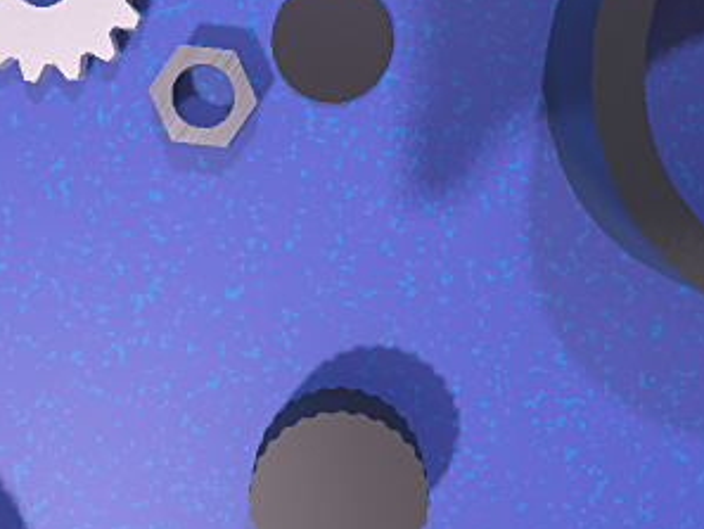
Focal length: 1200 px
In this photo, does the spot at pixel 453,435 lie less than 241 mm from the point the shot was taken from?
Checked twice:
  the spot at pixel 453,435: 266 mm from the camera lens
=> No.
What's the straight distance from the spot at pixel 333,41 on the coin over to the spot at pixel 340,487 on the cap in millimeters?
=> 92 mm.
